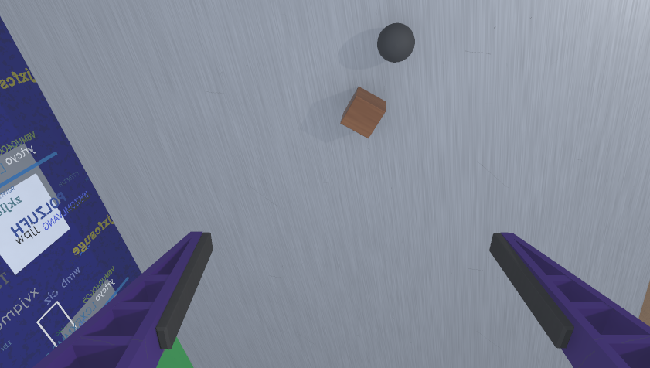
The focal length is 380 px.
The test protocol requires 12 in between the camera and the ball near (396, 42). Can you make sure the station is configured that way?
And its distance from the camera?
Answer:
11.8 in
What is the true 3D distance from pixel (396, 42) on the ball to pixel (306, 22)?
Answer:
3.3 in
